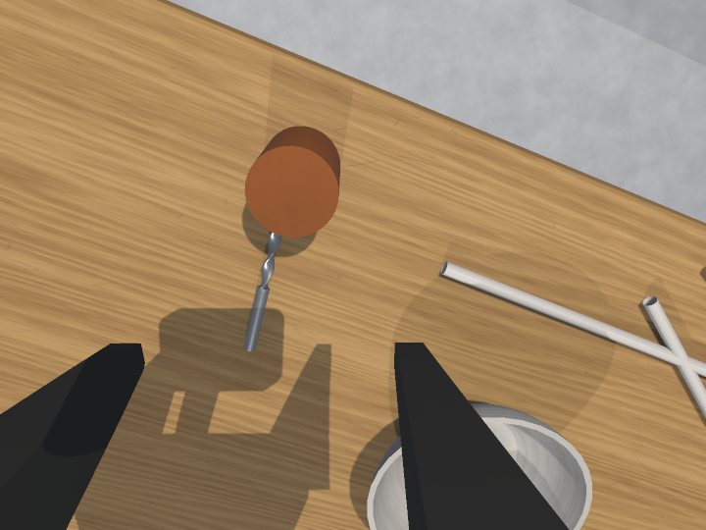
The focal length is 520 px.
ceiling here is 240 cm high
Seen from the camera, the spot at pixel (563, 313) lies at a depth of 25 cm.
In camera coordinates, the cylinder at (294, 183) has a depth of 18 cm.
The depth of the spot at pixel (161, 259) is 24 cm.
